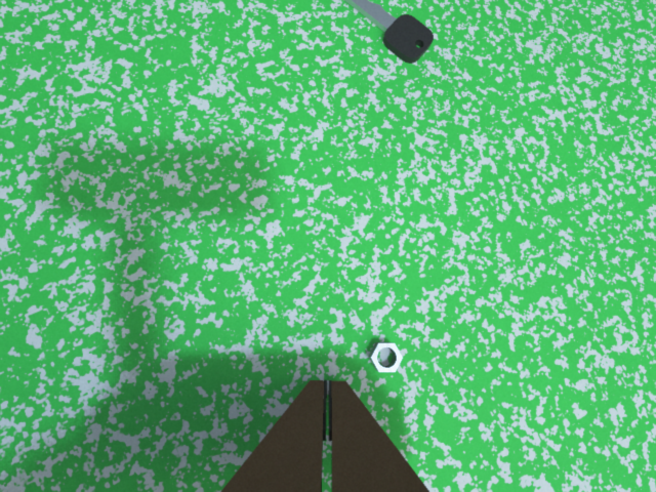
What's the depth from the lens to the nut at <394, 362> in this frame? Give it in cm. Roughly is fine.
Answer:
about 13cm
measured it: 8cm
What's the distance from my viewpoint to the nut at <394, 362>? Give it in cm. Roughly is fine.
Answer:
8cm
